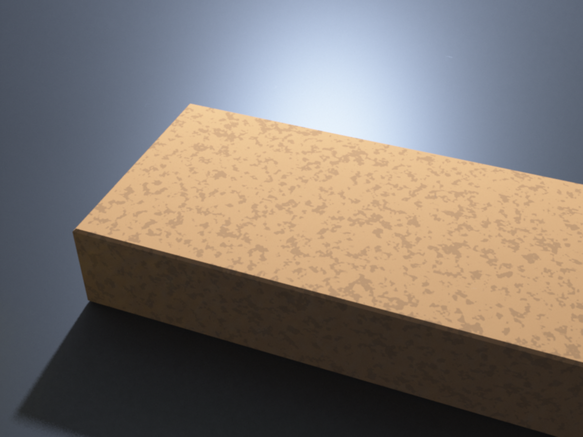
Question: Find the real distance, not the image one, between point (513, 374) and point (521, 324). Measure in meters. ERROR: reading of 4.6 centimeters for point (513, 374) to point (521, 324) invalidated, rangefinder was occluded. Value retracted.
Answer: ~0.012 m

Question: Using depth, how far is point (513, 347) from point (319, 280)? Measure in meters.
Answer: Somewhere around 0.05 m.

